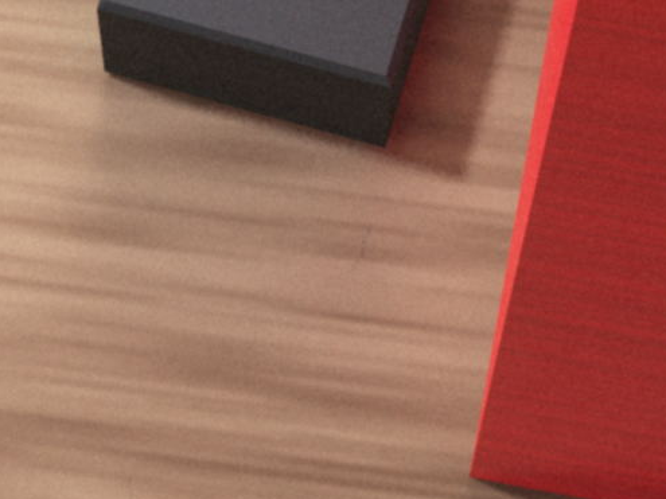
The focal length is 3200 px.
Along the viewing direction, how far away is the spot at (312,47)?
0.48 meters

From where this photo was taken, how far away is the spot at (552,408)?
0.446 meters

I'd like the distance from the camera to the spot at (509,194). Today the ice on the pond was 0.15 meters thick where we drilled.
0.502 meters

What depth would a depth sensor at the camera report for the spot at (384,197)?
0.501 meters

